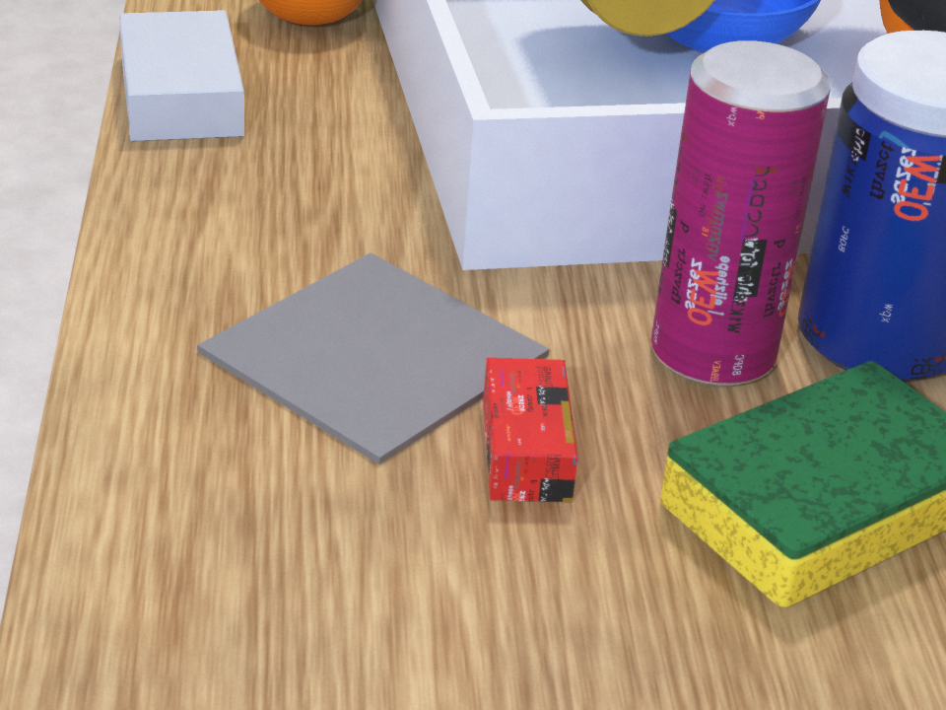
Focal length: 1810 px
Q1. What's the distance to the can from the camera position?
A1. 68.9 cm

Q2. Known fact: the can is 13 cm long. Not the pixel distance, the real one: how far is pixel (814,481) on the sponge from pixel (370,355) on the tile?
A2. 18 cm

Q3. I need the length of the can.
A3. 13 cm

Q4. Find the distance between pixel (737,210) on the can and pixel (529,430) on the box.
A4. 10.8 cm

